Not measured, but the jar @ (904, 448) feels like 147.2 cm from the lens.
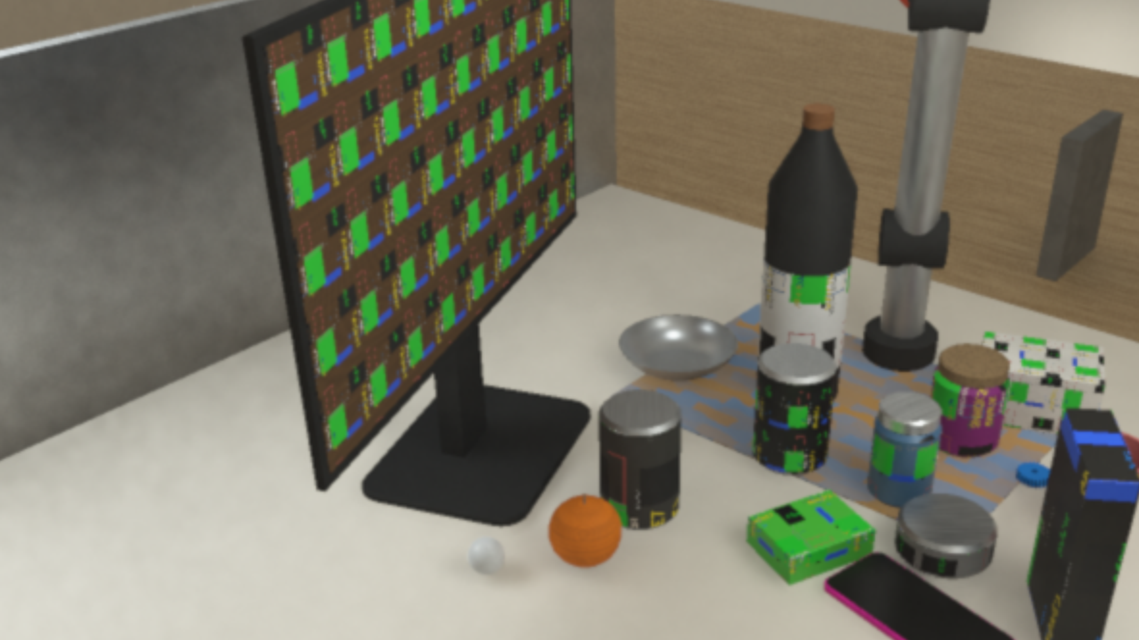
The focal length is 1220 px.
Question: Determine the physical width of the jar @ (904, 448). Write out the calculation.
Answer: Depth ≈ 110.4 cm
Edge pixels: (872, 444), (937, 454)
Size in the image = √((937 − 872)² + (454 − 444)²) = 66 px
True size = depth × size in the image ÷ focal length = 110.4 × 66 ÷ 1220 = 6.0 cm
